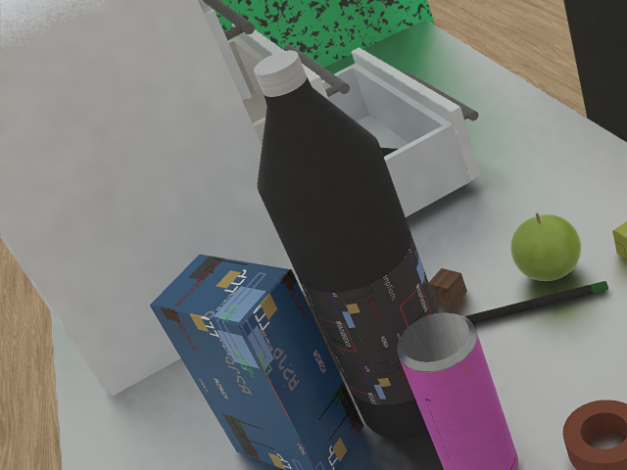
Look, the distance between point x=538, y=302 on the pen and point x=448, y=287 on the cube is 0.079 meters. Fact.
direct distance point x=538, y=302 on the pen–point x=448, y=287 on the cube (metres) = 0.079
